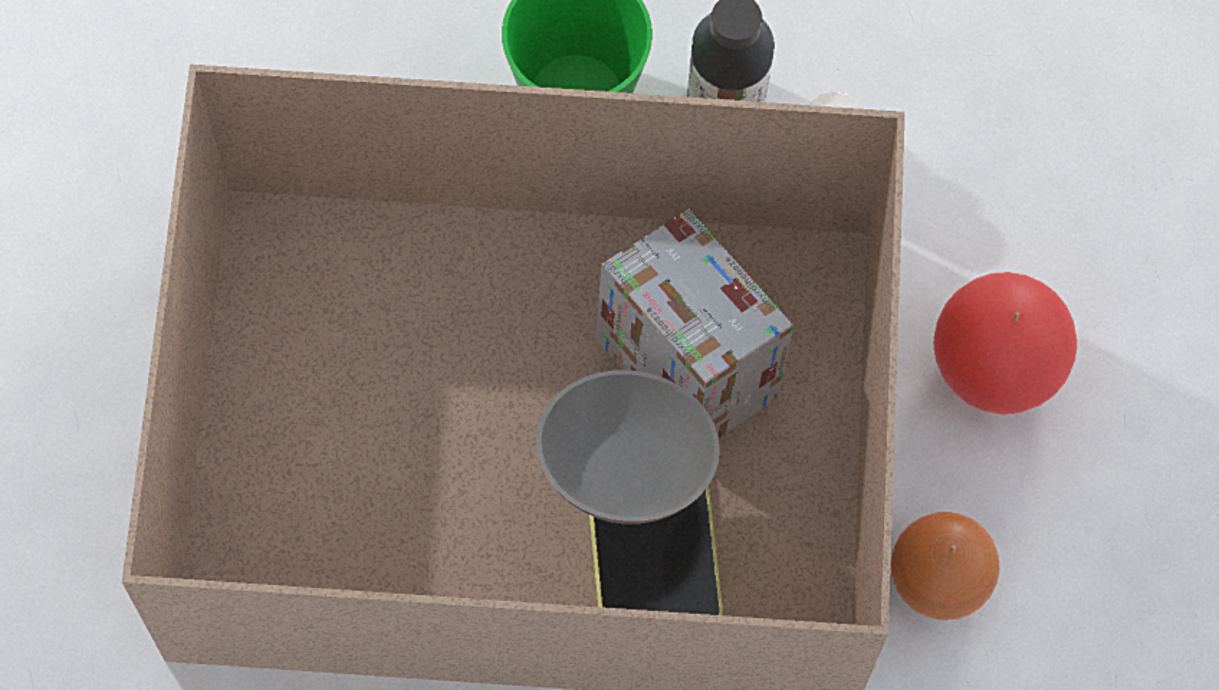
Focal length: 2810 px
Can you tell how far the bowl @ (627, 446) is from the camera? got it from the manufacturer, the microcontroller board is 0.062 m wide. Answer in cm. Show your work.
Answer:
Real size ≈ 10.3 cm
Endpoints: (536, 447), (719, 447)
Size in pixels = 719 − 536 = 183 px
Depth = focal length × real size / size in pixels = 2810 × 10.3 / 183 = 158.2 cm
